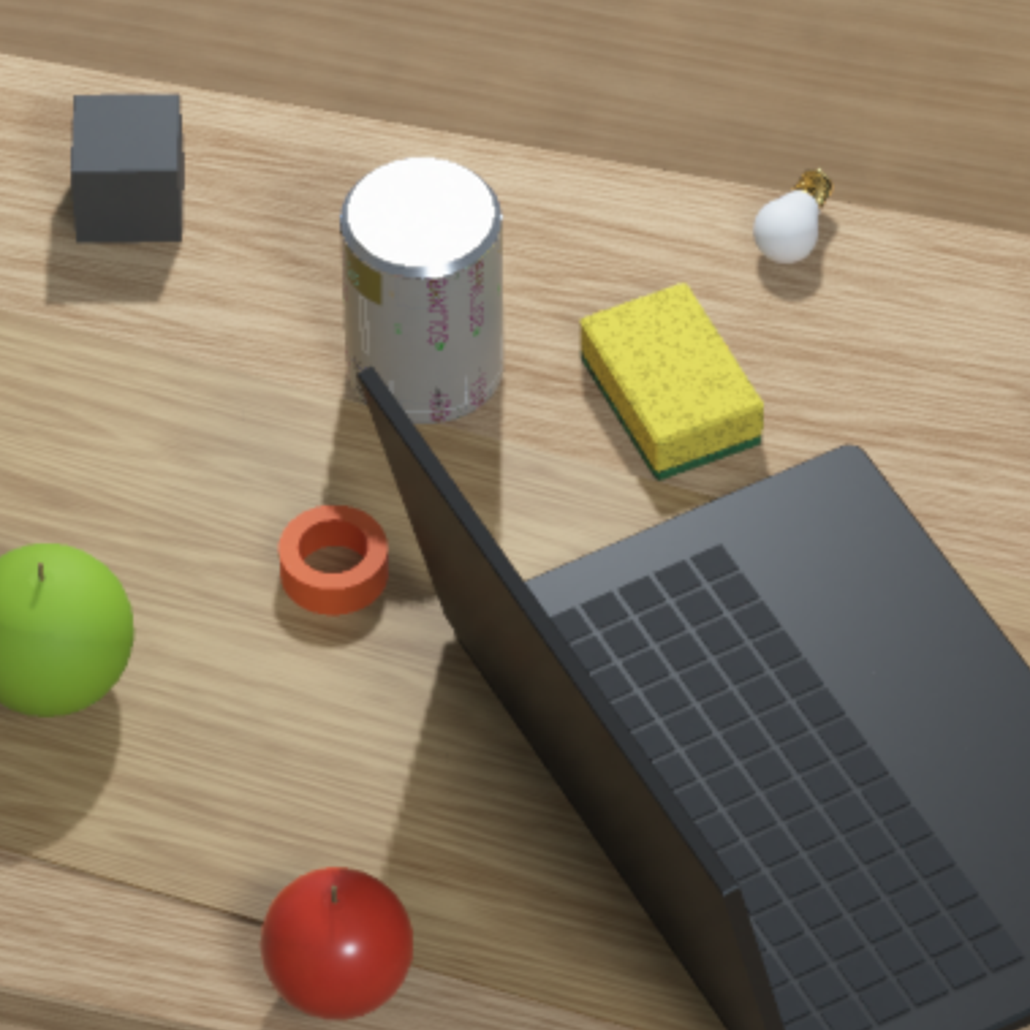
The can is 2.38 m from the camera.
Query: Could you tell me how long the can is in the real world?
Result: ~0.1 m
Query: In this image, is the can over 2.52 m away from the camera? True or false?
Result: false
